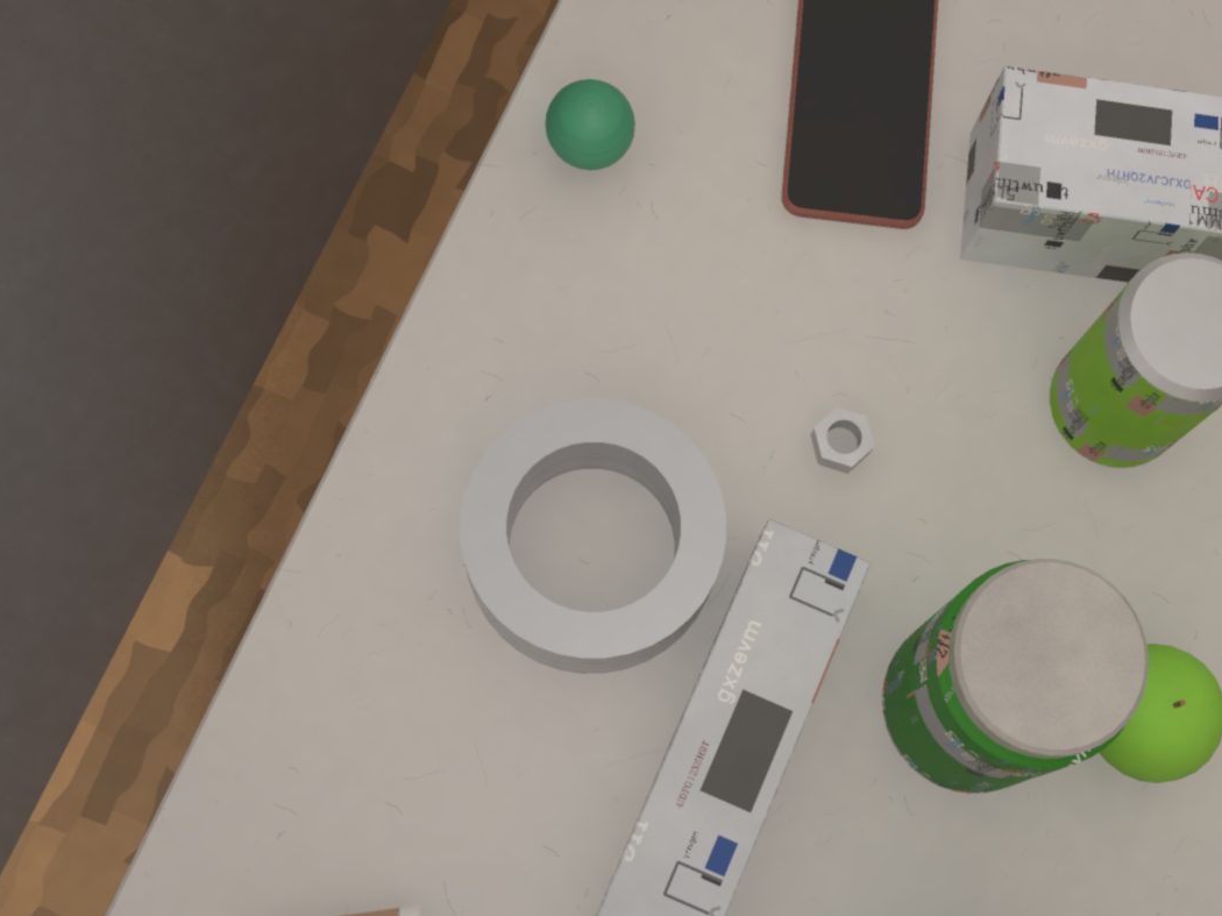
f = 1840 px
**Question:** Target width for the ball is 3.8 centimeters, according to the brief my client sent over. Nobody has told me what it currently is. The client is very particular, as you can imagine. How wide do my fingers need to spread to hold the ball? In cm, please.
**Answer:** 4.2 centimeters

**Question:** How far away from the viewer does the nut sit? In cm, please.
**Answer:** 86.6 centimeters

